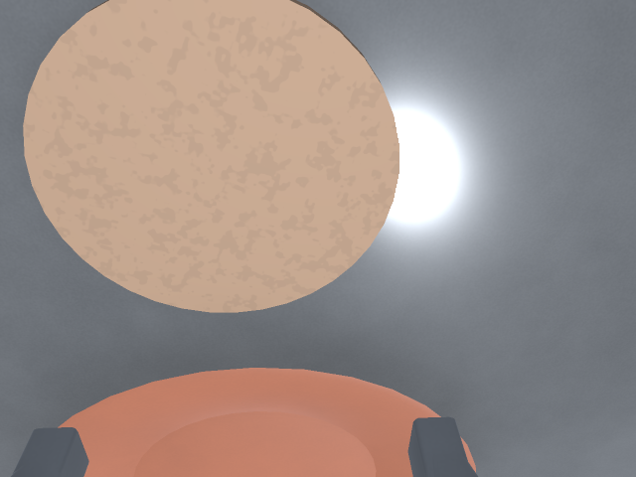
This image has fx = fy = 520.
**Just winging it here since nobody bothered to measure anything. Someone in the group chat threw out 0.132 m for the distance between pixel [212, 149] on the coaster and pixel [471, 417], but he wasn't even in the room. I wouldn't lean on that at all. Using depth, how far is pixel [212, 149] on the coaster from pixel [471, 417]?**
~0.154 m

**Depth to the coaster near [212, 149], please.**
~0.132 m

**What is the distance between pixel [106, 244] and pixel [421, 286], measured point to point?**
~0.097 m

